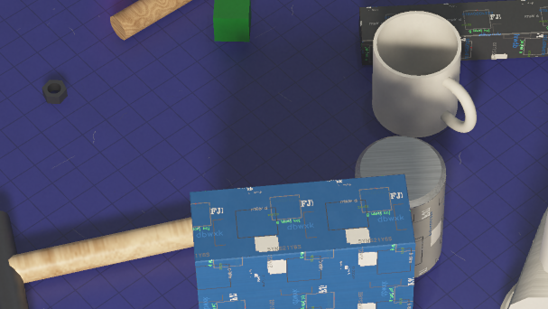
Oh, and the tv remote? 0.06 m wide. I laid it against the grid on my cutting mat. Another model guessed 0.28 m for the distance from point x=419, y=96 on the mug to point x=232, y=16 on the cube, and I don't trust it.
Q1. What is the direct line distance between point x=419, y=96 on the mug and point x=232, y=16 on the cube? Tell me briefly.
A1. approx 0.2 m

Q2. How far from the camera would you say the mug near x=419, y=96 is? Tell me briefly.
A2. Around 1.9 m.

